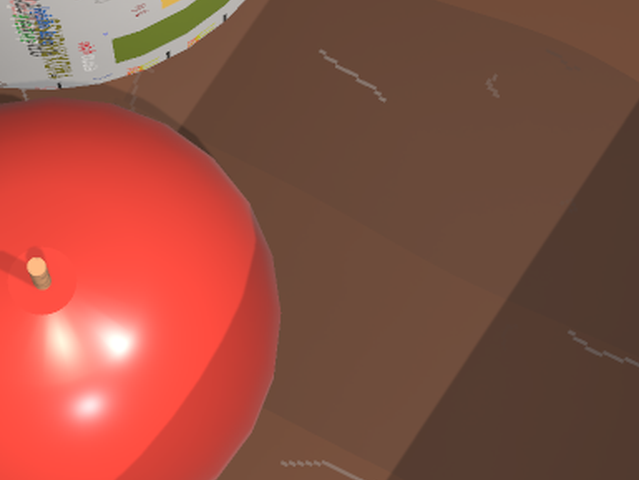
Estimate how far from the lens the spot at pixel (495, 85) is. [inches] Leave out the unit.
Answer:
17
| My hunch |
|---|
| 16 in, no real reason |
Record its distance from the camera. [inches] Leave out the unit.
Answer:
17
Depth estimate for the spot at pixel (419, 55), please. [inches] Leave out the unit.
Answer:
17
